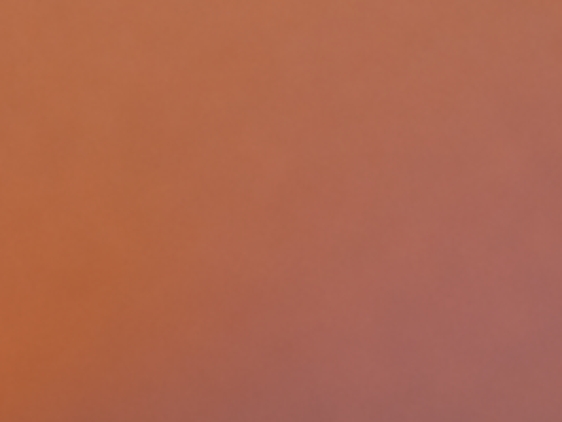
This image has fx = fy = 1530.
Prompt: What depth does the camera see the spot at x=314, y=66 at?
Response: ~21 centimetres.

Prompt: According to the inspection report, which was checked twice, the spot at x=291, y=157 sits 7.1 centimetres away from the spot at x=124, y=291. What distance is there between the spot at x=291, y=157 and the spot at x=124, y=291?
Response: 7.1 centimetres.

